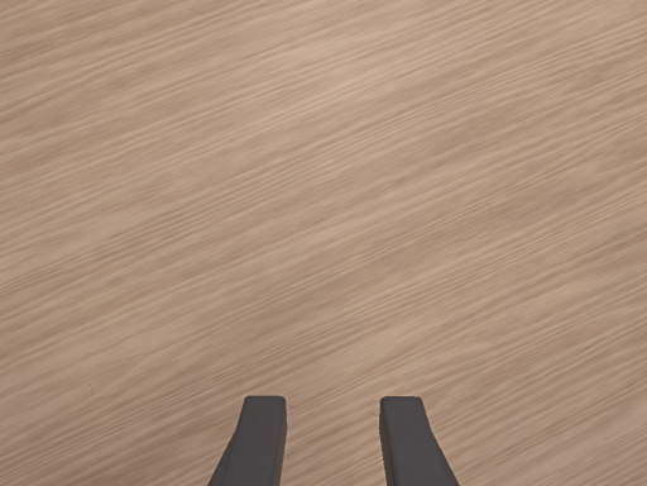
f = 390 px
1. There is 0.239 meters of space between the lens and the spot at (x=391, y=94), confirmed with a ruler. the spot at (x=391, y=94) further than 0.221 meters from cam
Yes.
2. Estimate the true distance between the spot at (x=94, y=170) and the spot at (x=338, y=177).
Roughly 0.14 meters.
